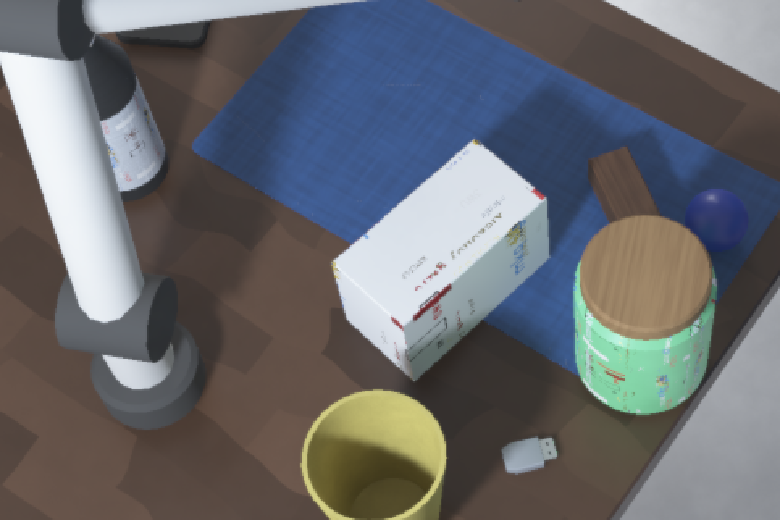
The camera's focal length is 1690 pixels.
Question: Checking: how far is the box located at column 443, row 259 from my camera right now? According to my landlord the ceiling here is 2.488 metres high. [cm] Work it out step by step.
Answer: Actual span ≈ 14.7 cm
Edge pixels: (362, 332), (525, 182)
Span in pixels = sqrt((525 - 362)^2 + (332 - 182)^2) = 222 px
Depth = focal length * actual span / span in pixels = 1690 * 14.7 / 222 = 111.9 cm
